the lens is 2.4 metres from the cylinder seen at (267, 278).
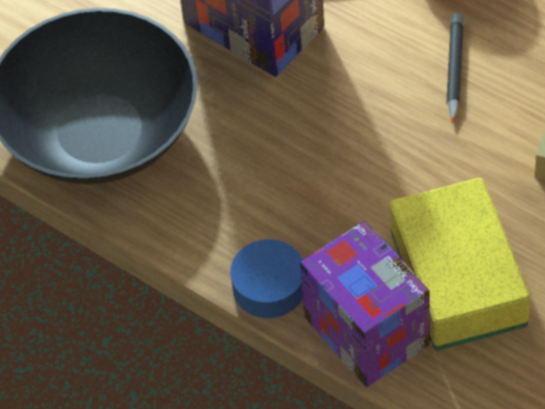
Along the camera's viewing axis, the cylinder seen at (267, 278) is 2.4 metres out.
